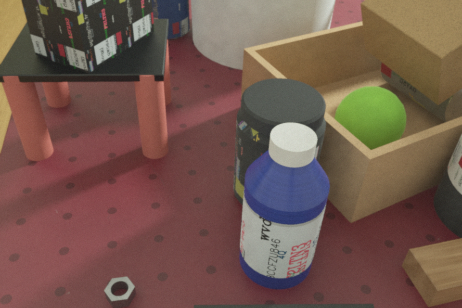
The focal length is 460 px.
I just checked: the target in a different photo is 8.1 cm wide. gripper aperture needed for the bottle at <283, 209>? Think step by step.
Depth ≈ 31.9 cm
Edge pixels: (243, 202), (324, 209)
Span in pixels = √((324 - 243)² + (209 - 202)²) = 81 px
Real span = depth · span in pixels / focal length = 31.9 · 81 / 460 = 5.6 cm
